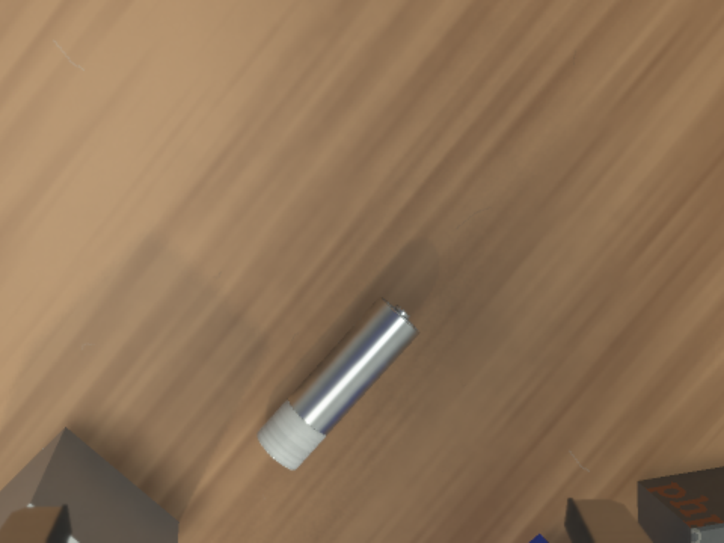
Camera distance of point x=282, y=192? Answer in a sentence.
Point x=282, y=192 is at a depth of 20.1 centimeters.
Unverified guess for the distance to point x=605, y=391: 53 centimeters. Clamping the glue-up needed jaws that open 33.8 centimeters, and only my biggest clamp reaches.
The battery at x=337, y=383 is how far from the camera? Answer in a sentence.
The battery at x=337, y=383 is at a depth of 20 centimeters.
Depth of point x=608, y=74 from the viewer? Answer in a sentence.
The distance from the camera to point x=608, y=74 is 21.2 centimeters.
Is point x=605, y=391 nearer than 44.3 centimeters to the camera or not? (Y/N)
Y
